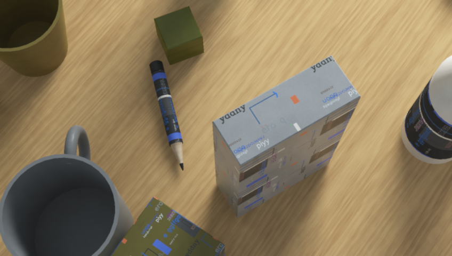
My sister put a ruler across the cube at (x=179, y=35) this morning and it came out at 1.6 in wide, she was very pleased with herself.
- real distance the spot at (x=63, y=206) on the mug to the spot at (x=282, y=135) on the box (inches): 10.5
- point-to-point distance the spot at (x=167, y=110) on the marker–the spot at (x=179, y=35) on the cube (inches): 3
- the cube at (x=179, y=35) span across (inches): 1.6
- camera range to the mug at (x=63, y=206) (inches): 26.6
